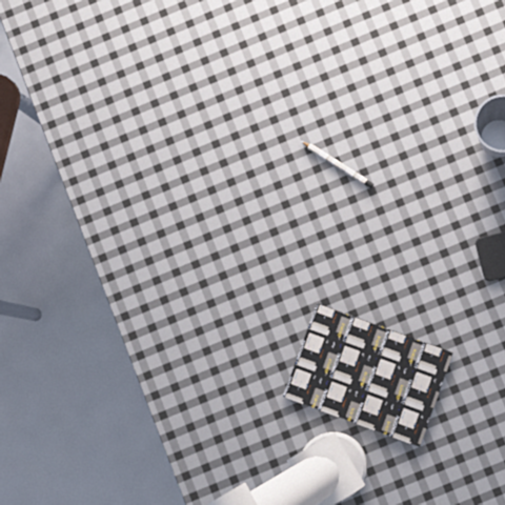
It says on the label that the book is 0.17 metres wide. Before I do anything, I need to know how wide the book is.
0.17 metres
